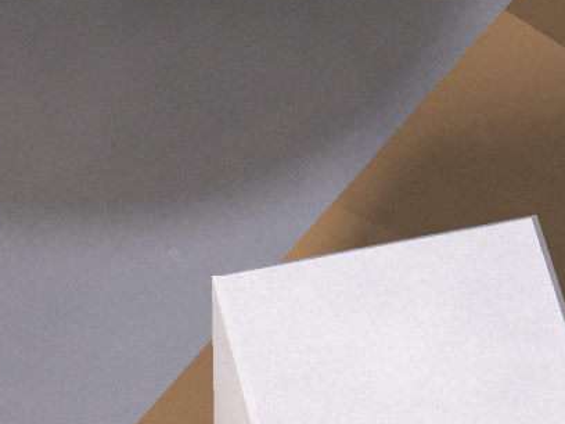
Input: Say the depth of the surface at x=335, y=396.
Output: 641mm
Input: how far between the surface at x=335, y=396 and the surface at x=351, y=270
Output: 23mm
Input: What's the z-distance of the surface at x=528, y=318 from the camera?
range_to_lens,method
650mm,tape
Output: 650mm
